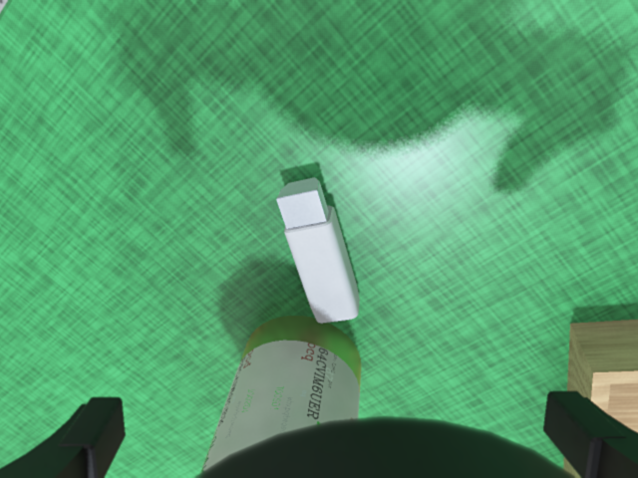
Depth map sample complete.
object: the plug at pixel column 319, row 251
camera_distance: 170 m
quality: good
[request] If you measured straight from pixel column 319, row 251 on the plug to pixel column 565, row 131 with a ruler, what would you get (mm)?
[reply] 83 millimeters
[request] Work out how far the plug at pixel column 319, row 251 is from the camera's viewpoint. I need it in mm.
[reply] That 170 m doesn't fit this picture. I'd estimate 170 millimeters.
